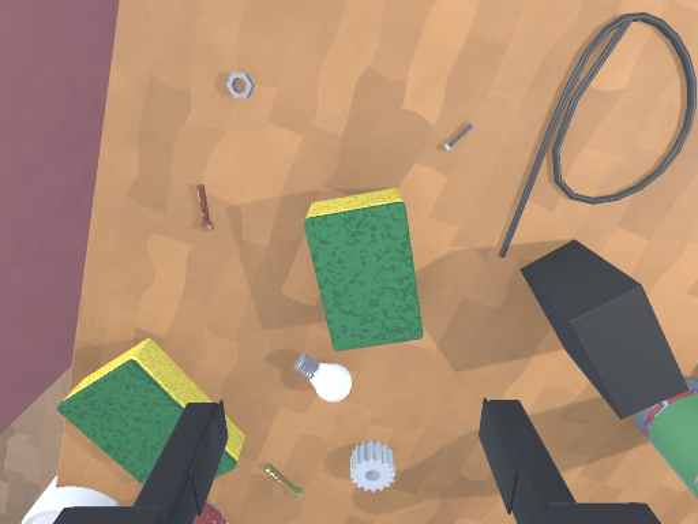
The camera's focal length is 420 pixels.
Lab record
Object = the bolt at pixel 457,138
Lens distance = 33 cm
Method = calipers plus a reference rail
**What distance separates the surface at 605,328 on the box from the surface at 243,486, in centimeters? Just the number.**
42

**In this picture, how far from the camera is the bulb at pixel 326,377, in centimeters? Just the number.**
39

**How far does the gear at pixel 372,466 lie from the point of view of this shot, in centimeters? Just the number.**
44

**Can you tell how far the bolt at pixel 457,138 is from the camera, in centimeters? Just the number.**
33

